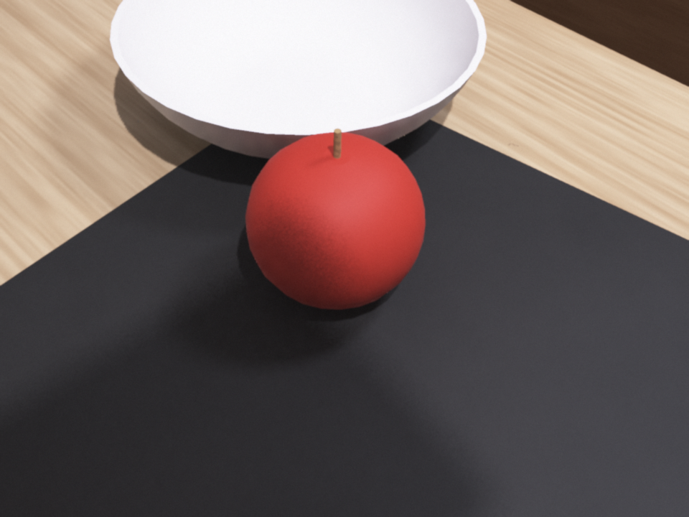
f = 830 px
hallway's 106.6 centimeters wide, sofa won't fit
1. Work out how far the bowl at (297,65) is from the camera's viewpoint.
approx. 39.8 centimeters
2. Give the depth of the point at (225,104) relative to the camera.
approx. 37.4 centimeters
